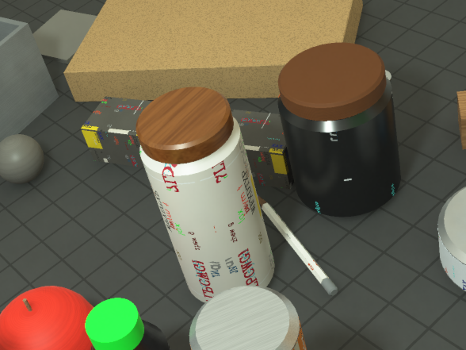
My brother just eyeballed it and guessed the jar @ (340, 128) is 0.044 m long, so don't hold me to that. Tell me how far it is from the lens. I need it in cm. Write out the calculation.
Physical size ≈ 12.3 cm
Edges: (329, 43), (347, 216)
Apparent size = √((347 - 329)² + (216 - 43)²) = 174 px
Focal length ≈ 850 px
Distance from the camera = focal length × physical size / apparent size = 850 × 12.3 / 174 = 60.1 cm
